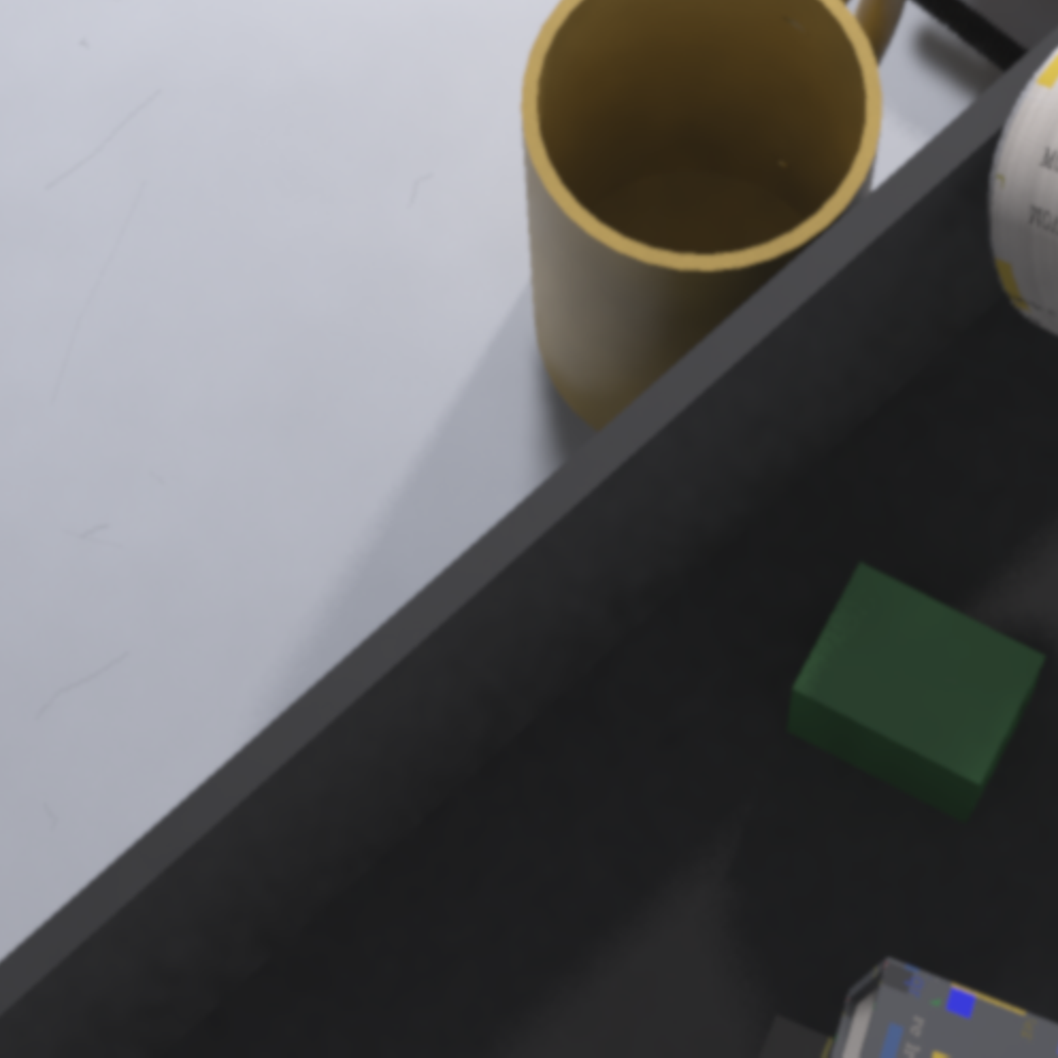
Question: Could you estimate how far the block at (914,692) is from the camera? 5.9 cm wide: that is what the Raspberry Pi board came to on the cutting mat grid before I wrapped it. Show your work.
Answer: Real size ≈ 4.3 cm
Endpoints: (818, 643), (1007, 741)
Size in the image = √((1007 − 818)² + (741 − 643)²) = 213 px
Focal length ≈ 3880 px
Depth = focal length × real size / size in the image = 3880 × 4.3 / 213 = 78.3 cm
